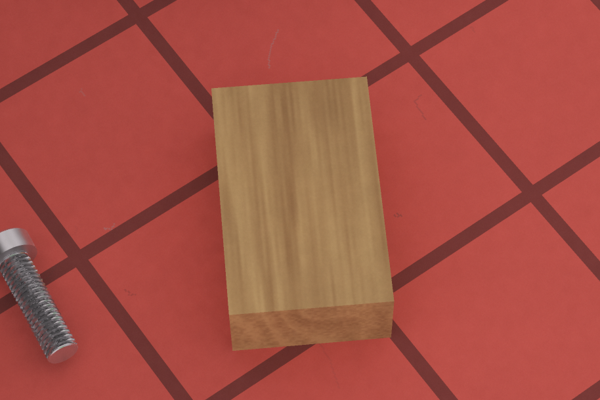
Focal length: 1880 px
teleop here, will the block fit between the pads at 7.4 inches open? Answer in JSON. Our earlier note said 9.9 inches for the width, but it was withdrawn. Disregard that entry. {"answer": true}
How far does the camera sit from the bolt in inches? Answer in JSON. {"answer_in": 17.3}
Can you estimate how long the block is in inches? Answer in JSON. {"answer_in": 2.5}
